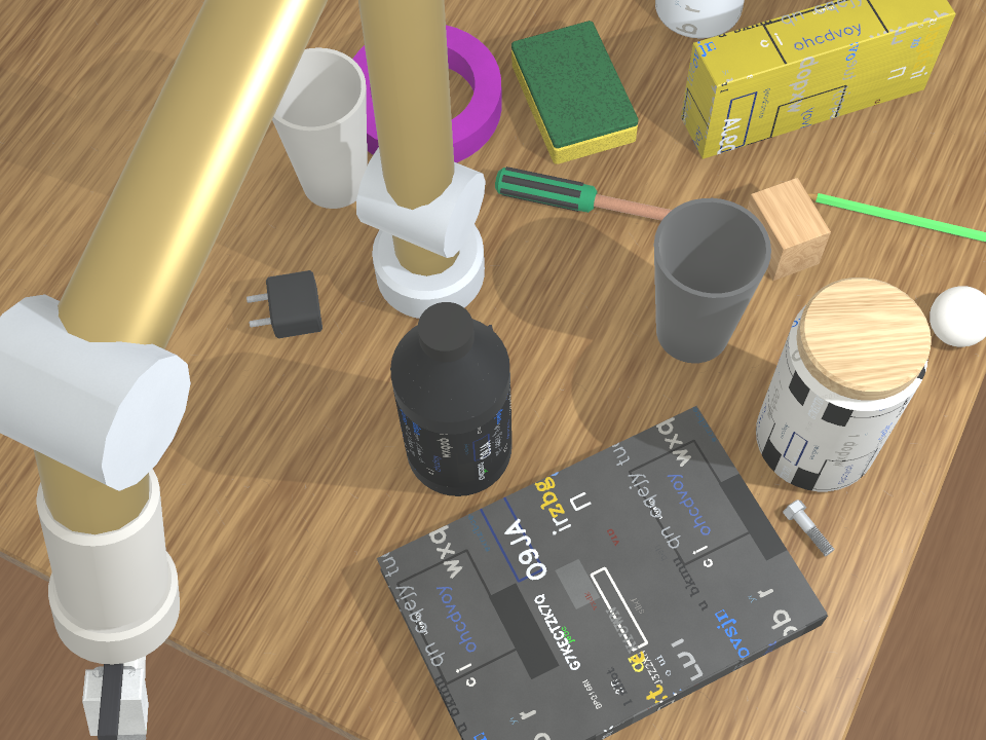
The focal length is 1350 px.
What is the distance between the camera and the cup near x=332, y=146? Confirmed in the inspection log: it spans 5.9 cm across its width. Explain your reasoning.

Actual span = 5.9 cm (your figure)
Endpoints: (276, 129), (366, 127)
Apparent span = sqrt((366 - 276)**2 + (129 - 127)**2) = 90 px
Depth = focal length * actual span / apparent span = 1350 * 5.9 / 90 = 88.5 cm
